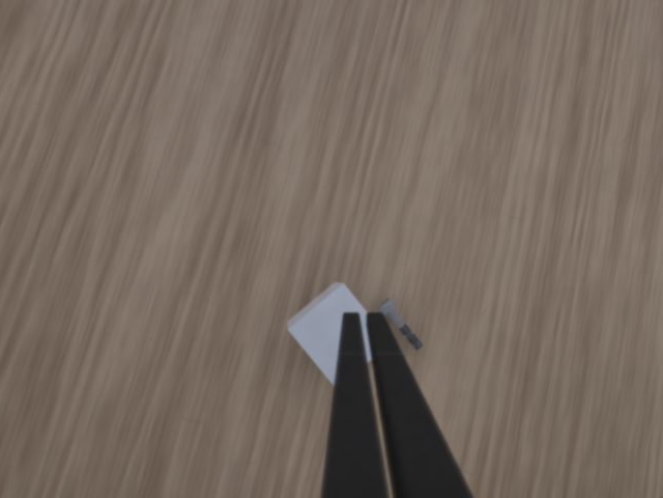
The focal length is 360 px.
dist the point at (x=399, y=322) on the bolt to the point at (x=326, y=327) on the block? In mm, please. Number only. 55
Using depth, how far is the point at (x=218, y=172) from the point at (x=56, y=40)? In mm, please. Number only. 120
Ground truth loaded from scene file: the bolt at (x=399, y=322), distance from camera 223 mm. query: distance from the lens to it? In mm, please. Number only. 223
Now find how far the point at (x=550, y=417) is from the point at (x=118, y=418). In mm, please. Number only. 274
